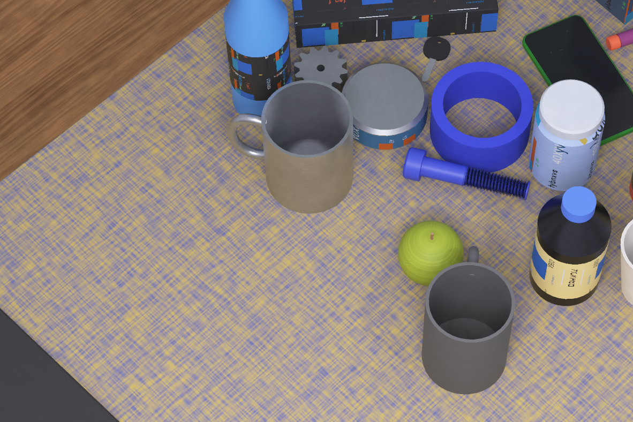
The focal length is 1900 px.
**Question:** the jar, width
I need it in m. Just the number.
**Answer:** 0.06

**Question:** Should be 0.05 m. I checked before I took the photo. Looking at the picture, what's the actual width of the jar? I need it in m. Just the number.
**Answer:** 0.05

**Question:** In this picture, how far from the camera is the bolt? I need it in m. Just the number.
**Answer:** 1.42

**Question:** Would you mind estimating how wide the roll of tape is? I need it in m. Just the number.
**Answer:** 0.08

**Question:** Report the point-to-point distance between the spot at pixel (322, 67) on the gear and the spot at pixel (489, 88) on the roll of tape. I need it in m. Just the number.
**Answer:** 0.13

